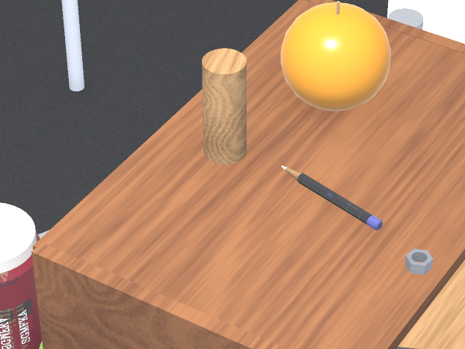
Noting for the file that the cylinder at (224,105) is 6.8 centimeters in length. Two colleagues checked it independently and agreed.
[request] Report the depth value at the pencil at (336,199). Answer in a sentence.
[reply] That's 89.1 centimeters.
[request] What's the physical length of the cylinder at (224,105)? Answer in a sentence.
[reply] It's 6.8 centimeters long.
